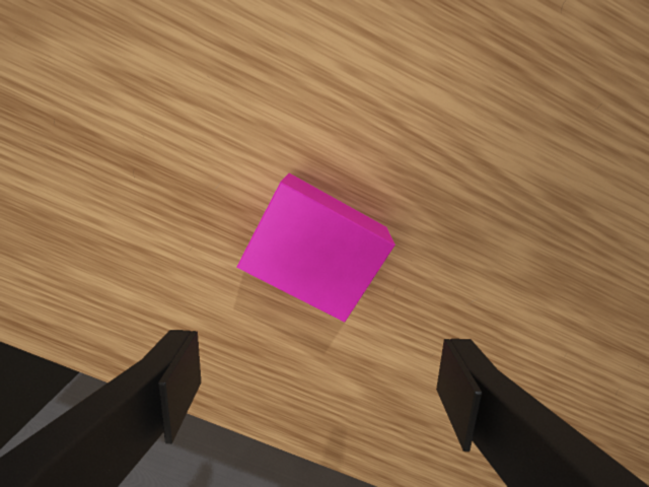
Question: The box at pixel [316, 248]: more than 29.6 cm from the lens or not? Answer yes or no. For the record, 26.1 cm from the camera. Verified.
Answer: no

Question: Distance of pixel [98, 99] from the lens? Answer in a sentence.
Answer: The depth of pixel [98, 99] is 28.1 cm.

